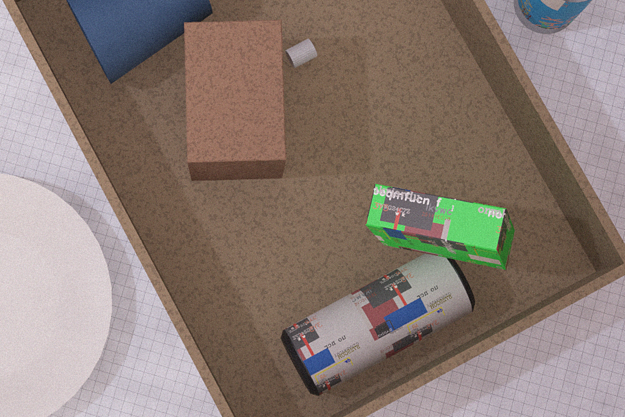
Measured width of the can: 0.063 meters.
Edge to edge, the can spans 0.063 meters.
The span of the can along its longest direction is 0.163 meters.
